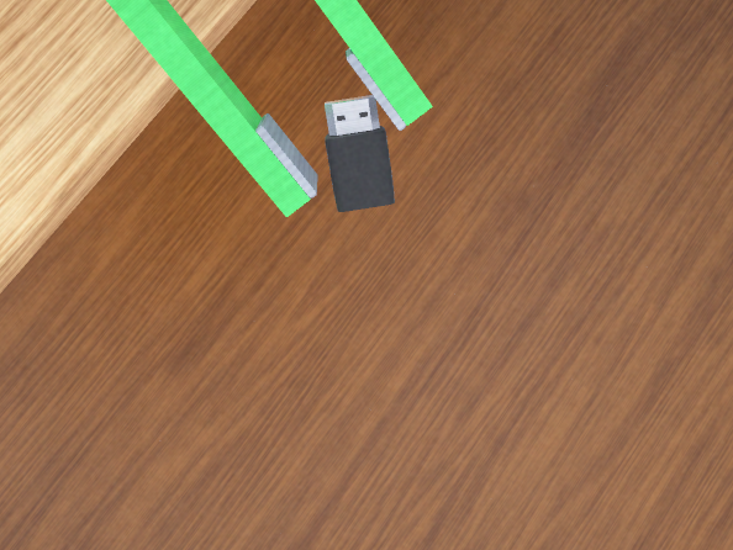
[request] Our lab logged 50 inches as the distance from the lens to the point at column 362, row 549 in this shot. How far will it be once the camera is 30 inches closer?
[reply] 20 inches
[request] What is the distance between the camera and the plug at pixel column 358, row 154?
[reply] 9.6 inches
